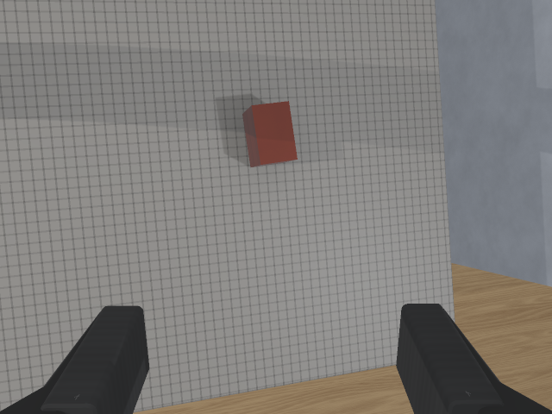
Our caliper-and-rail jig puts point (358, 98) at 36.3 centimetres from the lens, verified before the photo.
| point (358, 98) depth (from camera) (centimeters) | 36.3 |
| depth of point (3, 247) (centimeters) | 30.8 |
